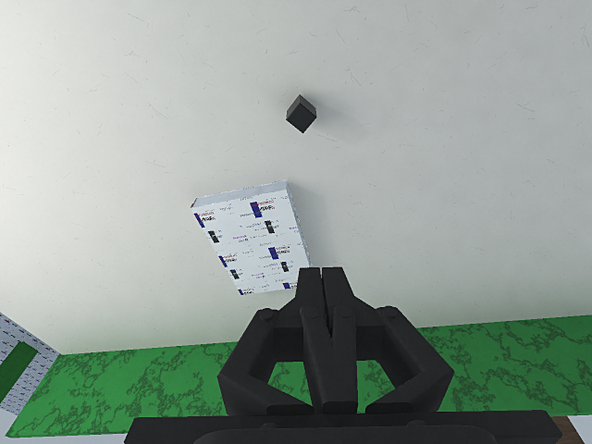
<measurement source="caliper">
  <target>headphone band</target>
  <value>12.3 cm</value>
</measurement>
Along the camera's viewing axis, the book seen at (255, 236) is 50.9 cm out.
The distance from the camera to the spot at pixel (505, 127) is 41.1 cm.
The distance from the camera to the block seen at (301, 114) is 36.2 cm.
